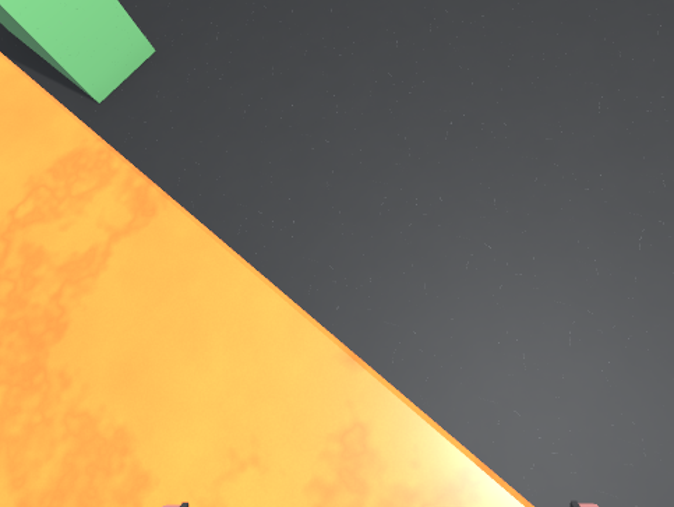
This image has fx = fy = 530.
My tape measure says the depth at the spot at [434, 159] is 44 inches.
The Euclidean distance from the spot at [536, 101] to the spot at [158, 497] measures 43.8 inches.
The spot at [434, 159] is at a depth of 44 inches.
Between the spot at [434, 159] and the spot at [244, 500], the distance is 39 inches.
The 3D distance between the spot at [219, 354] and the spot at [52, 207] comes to 5.4 inches.
